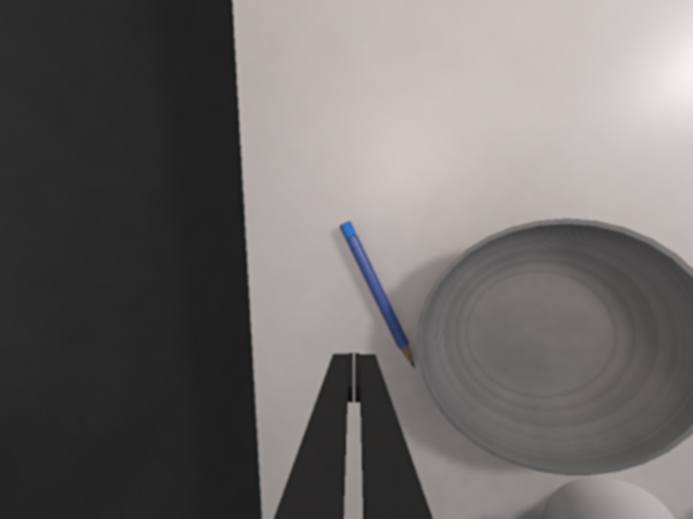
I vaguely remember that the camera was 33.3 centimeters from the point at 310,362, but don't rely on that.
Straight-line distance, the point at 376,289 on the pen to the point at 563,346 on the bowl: 13.8 centimeters.
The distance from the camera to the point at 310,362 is 27.2 centimeters.
